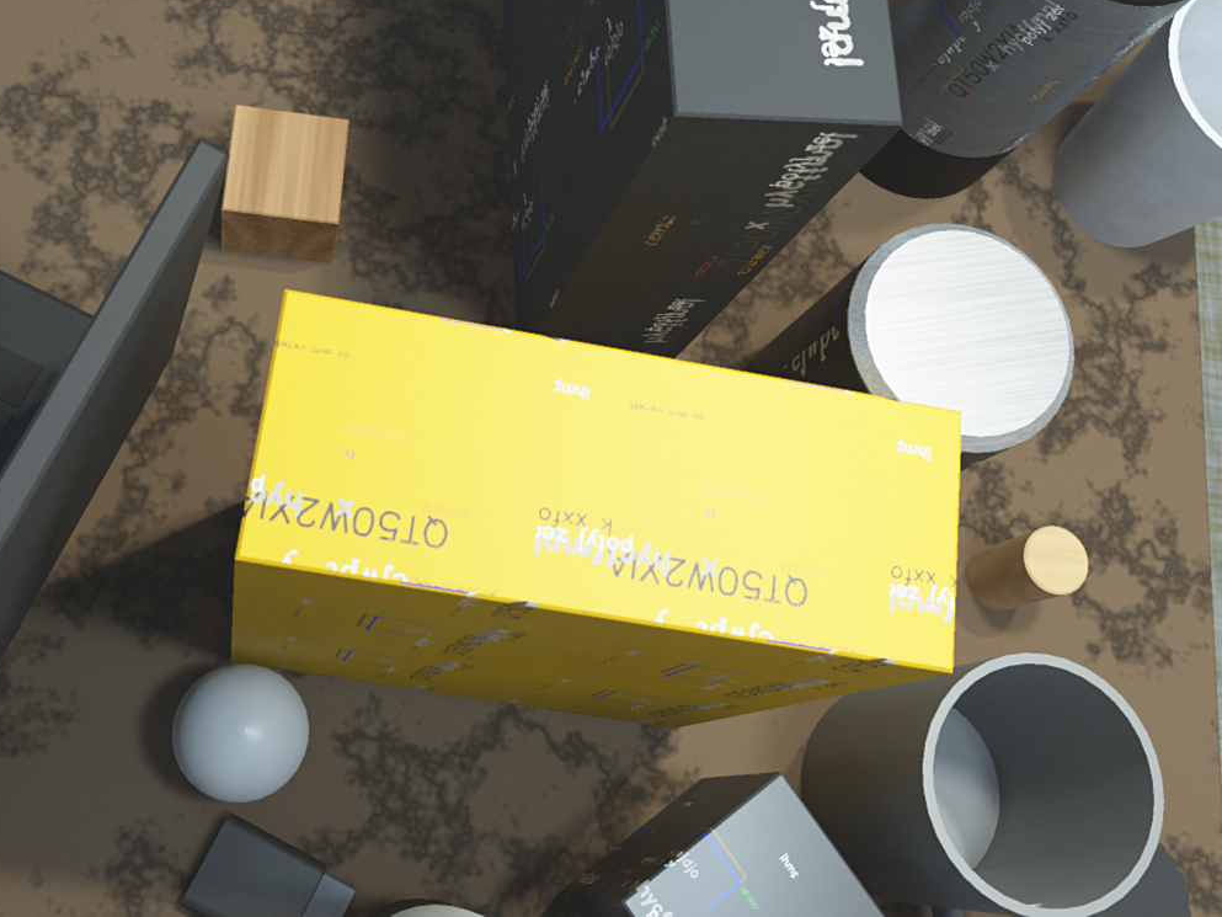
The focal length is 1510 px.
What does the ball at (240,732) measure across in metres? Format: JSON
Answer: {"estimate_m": 0.041}
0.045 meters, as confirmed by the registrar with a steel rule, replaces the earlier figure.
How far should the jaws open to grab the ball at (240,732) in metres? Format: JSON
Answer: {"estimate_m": 0.045}
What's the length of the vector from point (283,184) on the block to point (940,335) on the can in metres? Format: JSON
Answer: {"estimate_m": 0.24}
